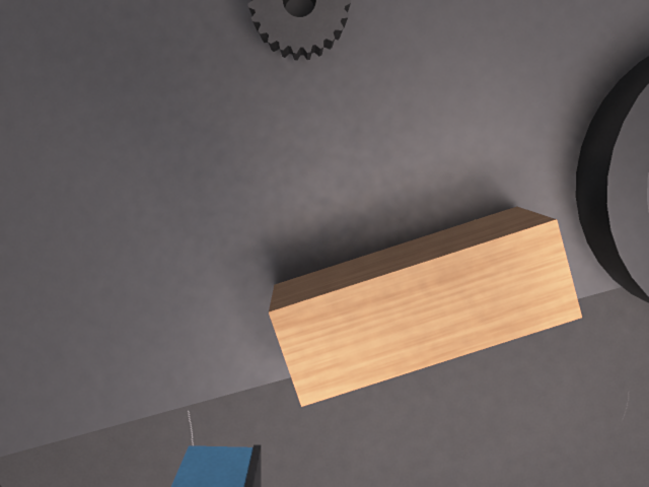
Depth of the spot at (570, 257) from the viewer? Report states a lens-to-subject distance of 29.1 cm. 29.1 cm
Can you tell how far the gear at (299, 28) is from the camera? About 24.6 cm
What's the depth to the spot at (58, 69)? About 27 cm
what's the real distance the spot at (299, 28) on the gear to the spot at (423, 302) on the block About 11.8 cm
